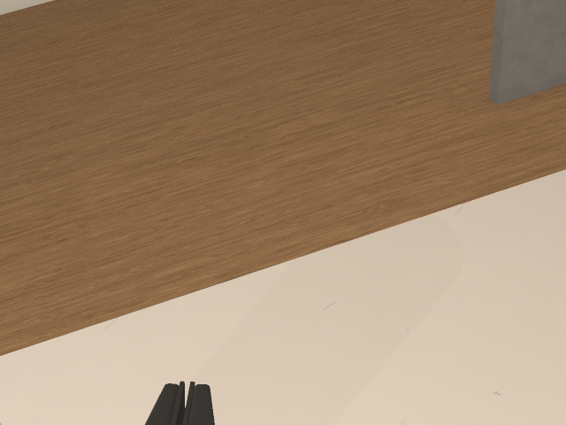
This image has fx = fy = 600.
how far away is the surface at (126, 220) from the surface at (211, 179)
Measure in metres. 0.333 m.
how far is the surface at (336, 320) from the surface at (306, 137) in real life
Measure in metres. 1.939 m.
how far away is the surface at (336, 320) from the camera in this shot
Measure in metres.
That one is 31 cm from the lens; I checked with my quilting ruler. 0.31 m.
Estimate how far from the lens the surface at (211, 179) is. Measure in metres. 2.103 m.
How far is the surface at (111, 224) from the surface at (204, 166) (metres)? 0.406 m.
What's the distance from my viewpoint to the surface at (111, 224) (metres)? 1.985 m.
